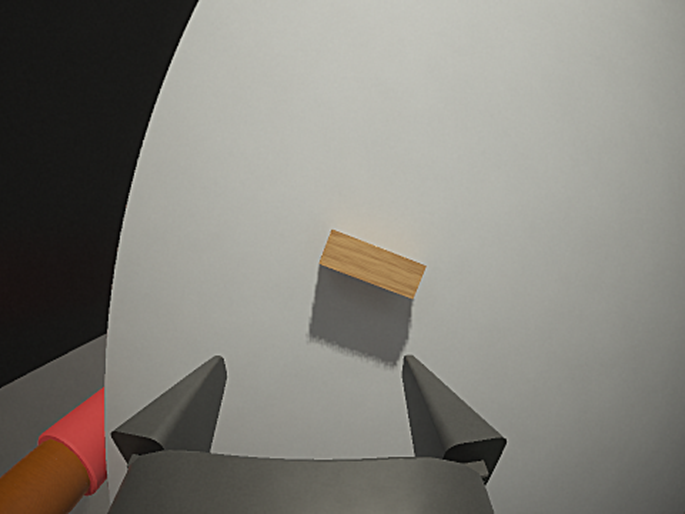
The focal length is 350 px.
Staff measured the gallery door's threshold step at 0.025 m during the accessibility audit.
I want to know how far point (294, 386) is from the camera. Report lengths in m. About 0.272 m
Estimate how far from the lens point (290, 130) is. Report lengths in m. About 0.255 m
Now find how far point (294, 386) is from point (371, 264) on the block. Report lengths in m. About 0.121 m
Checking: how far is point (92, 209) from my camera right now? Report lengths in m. About 0.573 m
